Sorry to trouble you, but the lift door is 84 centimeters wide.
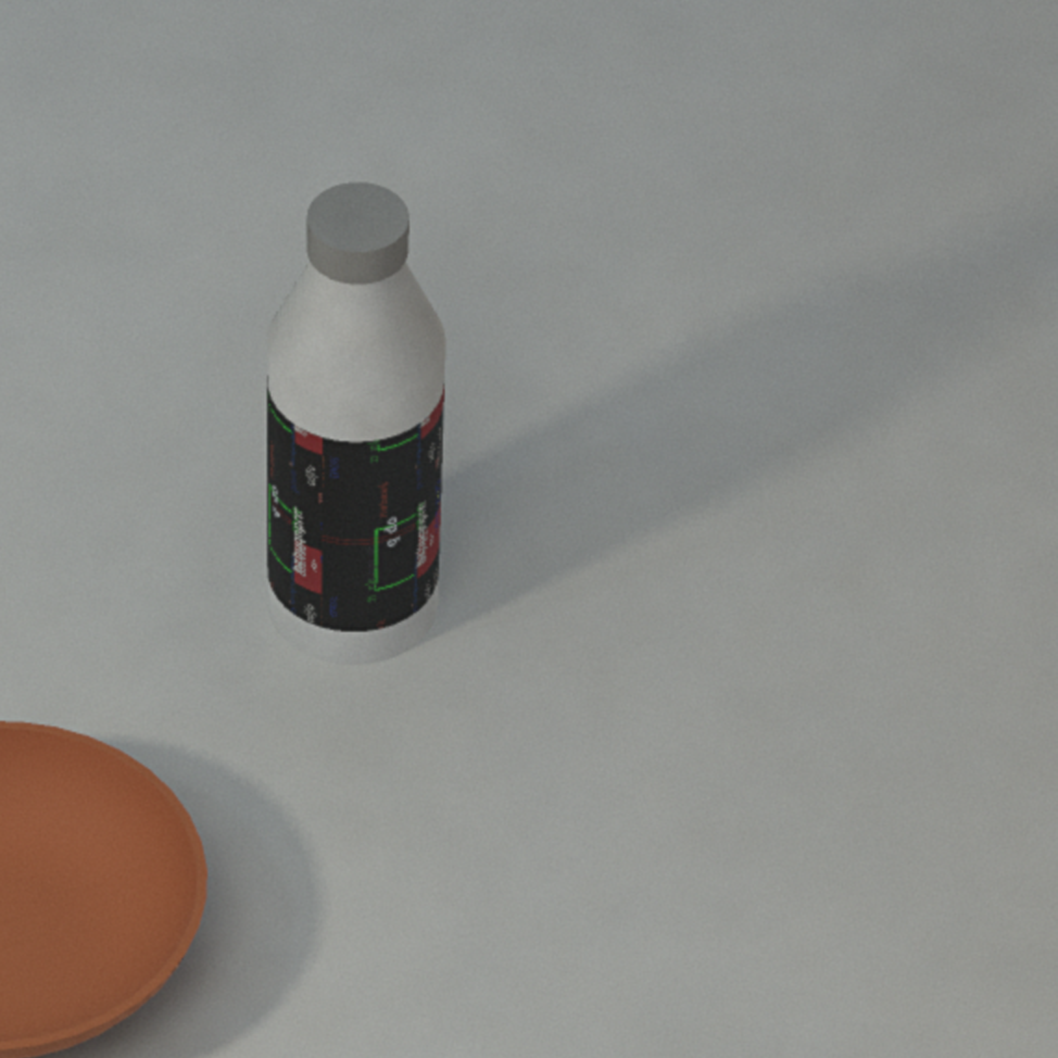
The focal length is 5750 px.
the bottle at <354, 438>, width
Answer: 5 centimeters.
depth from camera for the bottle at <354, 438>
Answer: 171 centimeters.
